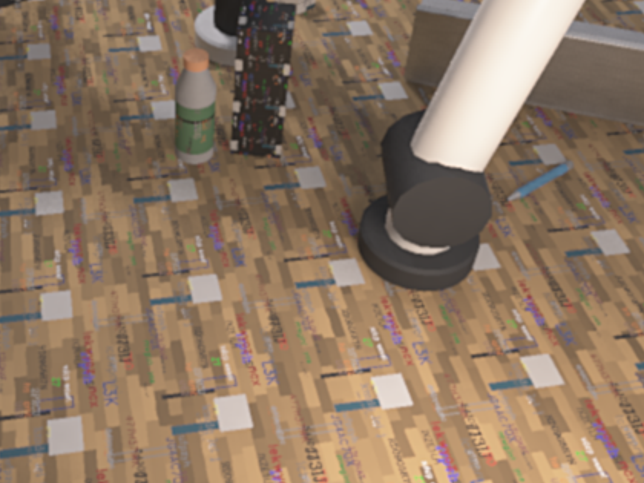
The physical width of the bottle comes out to 4.8 cm.
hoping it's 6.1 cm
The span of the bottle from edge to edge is 4.8 cm.
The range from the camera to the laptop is 114.3 cm.
